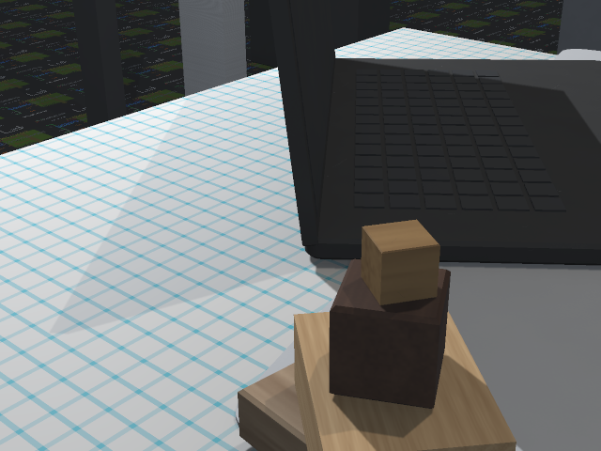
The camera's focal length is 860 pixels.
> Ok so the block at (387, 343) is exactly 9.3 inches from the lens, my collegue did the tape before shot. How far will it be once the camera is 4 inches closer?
5.3 inches.
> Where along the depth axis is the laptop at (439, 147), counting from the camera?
20.9 inches.
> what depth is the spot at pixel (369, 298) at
9.4 inches.
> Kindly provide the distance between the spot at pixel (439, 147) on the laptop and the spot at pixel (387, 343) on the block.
12.3 inches.
